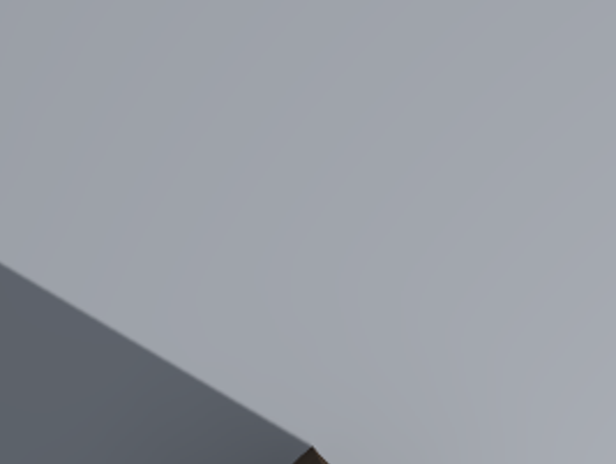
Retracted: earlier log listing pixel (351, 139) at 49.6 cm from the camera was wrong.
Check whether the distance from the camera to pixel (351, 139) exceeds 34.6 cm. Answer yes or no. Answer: no
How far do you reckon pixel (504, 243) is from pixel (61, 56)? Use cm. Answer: 9.5 cm
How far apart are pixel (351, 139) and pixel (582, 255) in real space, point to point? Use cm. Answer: 5.3 cm
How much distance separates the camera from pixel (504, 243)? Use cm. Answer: 25.5 cm
